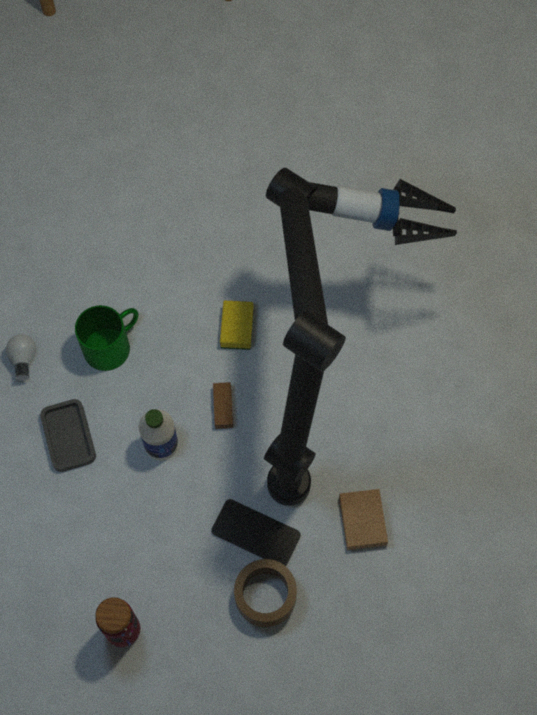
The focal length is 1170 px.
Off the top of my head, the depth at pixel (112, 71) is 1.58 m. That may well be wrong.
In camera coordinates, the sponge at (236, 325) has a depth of 2.15 m.
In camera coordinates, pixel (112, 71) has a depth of 2.42 m.
